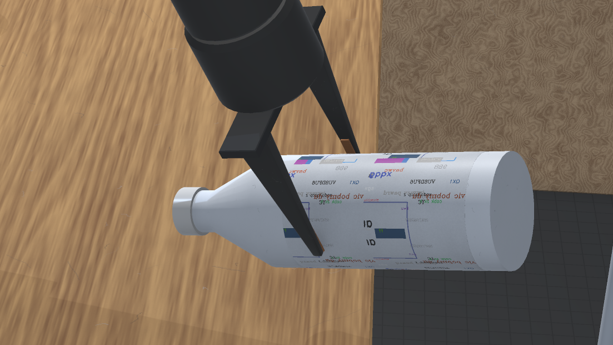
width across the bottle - 6.7 cm.
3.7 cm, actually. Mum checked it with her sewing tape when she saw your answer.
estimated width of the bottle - 3.7 cm.
